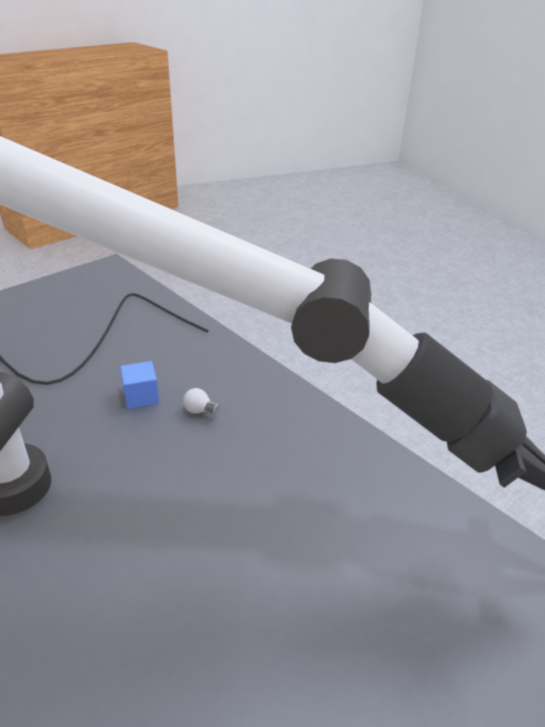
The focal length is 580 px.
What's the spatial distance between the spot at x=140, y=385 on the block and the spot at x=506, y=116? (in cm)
319.8cm
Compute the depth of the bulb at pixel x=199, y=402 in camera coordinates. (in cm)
72.2cm
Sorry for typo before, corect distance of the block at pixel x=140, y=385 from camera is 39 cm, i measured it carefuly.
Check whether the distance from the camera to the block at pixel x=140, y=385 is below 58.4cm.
yes
